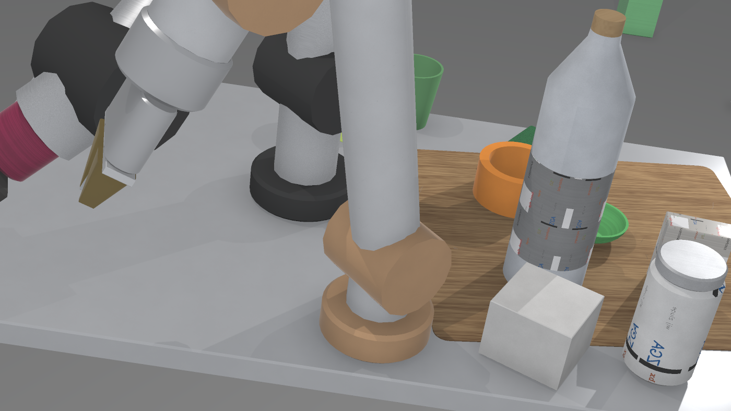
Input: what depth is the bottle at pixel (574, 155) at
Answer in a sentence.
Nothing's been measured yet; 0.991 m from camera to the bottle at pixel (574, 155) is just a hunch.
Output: The camera is separated from the bottle at pixel (574, 155) by 1.094 m.
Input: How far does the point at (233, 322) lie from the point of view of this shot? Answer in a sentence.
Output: Along the camera's viewing axis, the point at (233, 322) is 1.101 m out.
